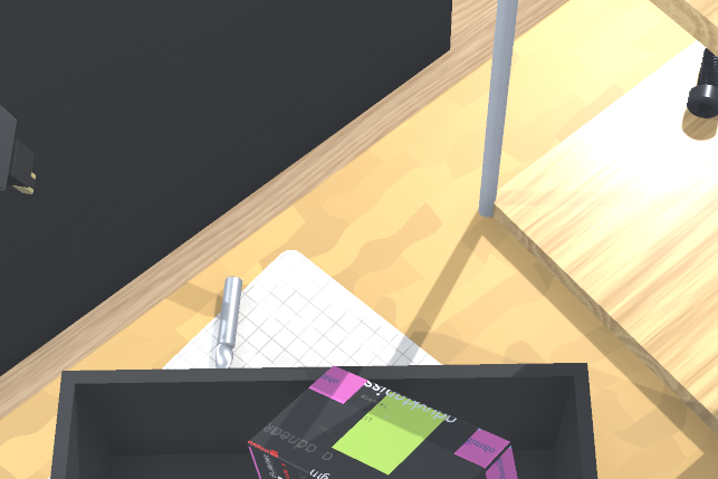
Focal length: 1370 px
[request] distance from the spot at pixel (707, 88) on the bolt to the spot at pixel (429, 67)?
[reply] About 838 mm.
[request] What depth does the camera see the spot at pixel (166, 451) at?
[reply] About 876 mm.
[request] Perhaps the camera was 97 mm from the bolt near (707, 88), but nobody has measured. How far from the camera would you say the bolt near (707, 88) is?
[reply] About 960 mm.
